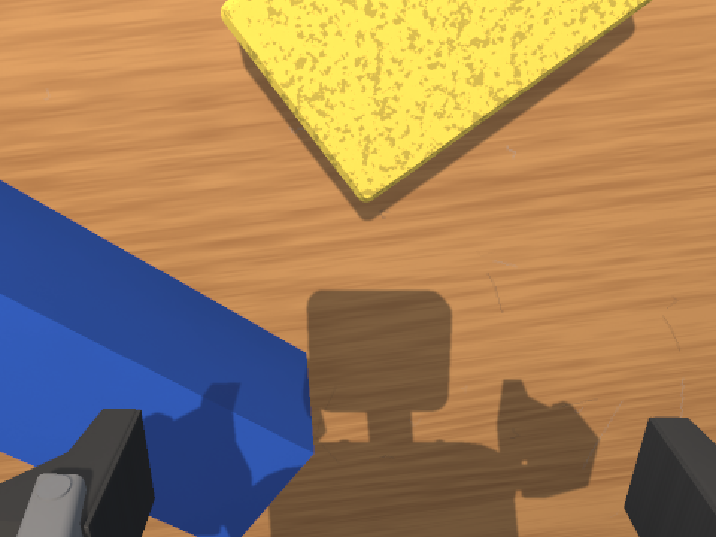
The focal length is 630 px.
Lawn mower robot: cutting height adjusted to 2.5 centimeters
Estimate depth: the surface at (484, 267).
Depth: 25.4 centimeters.

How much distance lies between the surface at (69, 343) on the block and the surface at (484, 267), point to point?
Around 15.6 centimeters, point to point.

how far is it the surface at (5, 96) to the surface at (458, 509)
About 26.4 centimeters.

